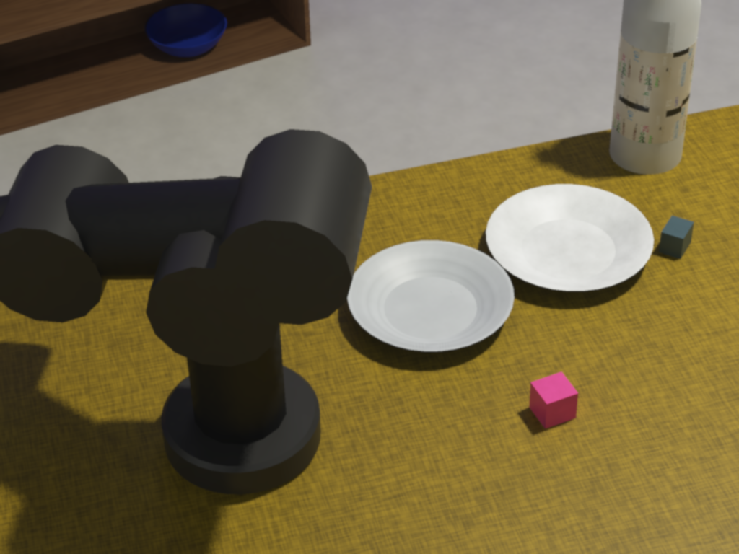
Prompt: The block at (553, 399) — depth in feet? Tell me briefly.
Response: The distance from the camera to the block at (553, 399) is 4.7 feet.

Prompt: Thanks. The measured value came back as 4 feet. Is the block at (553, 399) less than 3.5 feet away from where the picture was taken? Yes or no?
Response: no

